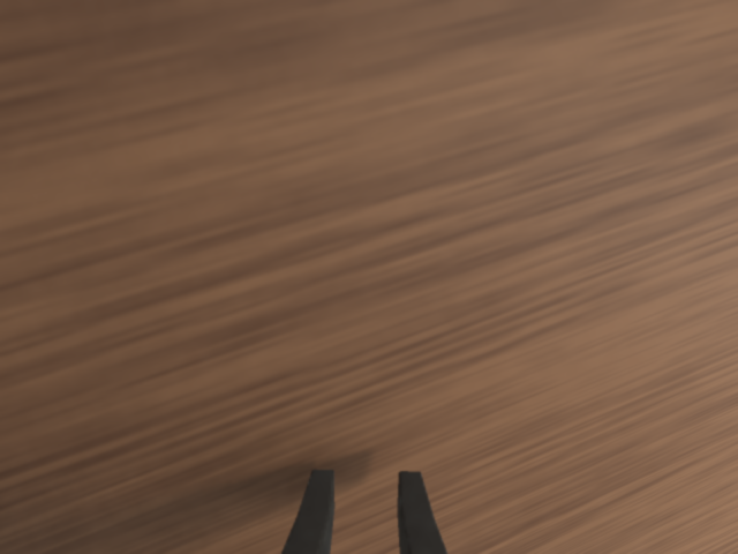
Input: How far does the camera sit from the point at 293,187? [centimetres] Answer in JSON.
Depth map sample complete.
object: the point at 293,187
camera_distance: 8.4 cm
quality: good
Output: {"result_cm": 8.4}
